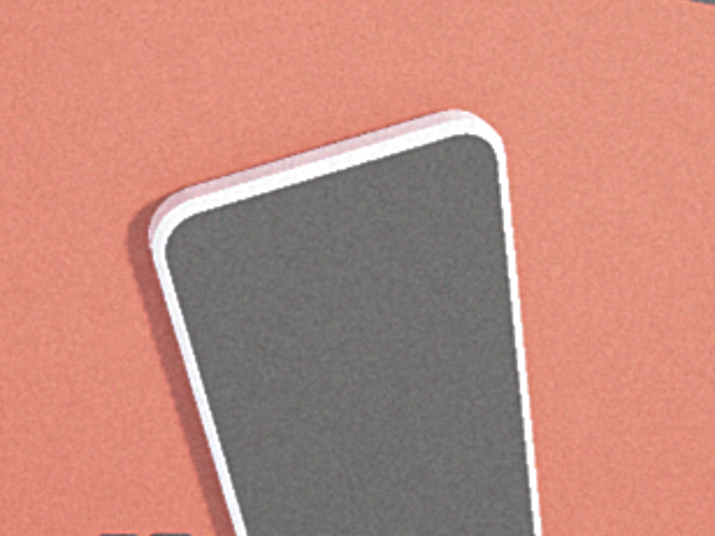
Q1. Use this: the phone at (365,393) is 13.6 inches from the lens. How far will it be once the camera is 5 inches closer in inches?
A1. 8.6

